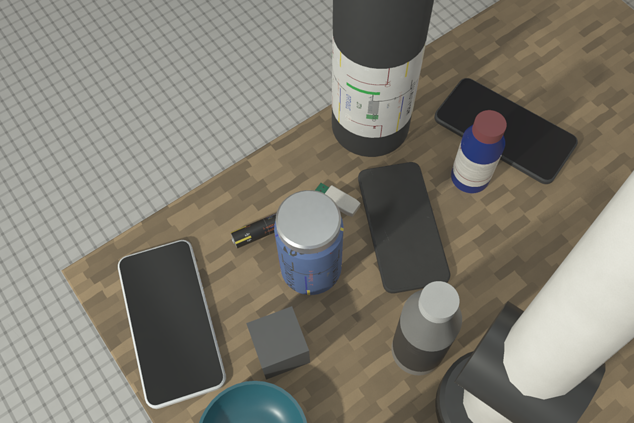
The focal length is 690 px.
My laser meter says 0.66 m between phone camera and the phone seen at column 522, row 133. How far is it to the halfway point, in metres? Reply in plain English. It works out to 0.33 m.
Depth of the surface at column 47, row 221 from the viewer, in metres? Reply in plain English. The surface at column 47, row 221 has a depth from the camera of 1.528 m.
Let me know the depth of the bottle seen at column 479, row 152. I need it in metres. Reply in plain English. The bottle seen at column 479, row 152 has a depth from the camera of 0.581 m.
